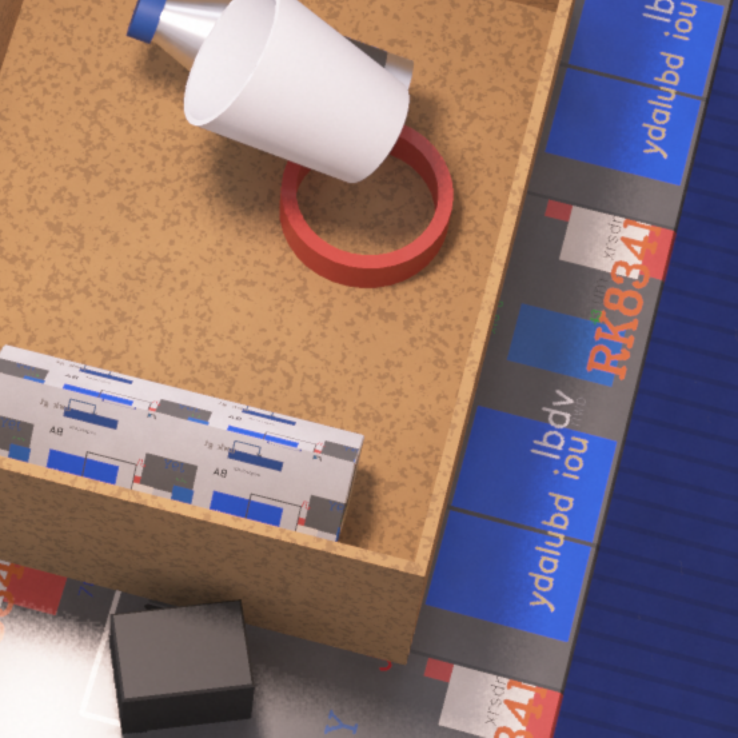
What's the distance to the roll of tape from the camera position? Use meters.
2.1

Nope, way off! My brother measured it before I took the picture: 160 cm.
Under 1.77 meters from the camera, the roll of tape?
yes

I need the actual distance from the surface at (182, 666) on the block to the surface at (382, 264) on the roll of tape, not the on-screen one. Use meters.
0.2

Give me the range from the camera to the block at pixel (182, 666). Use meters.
1.51

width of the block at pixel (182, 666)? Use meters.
0.05

